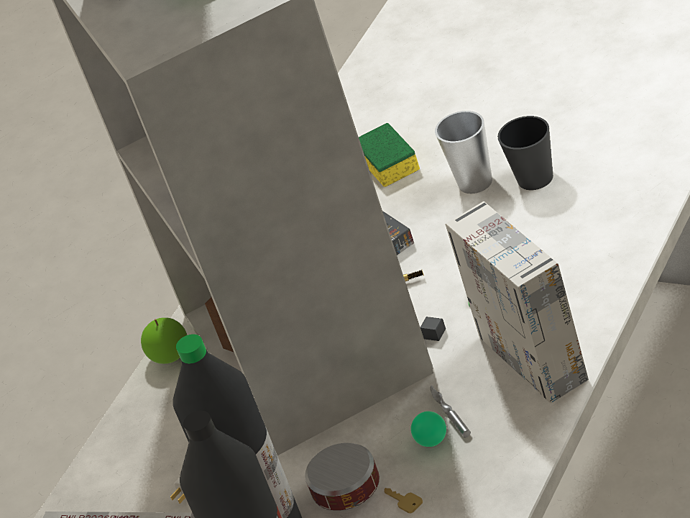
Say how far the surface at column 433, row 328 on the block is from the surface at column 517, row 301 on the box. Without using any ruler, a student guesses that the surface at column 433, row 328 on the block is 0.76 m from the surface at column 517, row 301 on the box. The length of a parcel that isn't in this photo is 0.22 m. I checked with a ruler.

0.24 m

